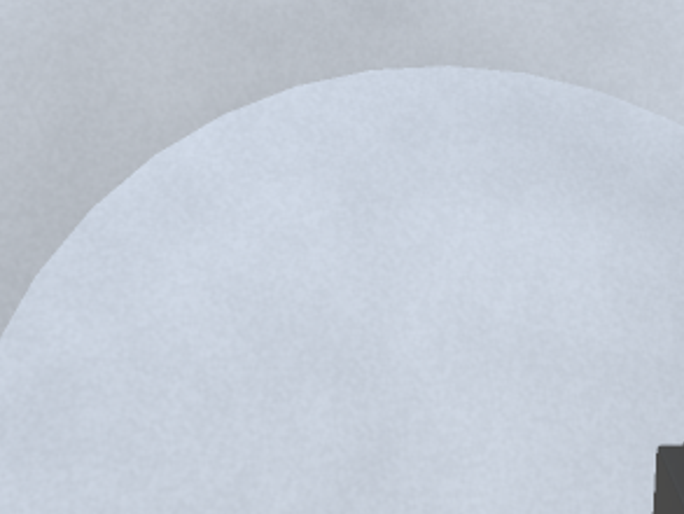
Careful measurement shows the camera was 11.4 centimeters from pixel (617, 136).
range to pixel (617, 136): 11.4 centimeters
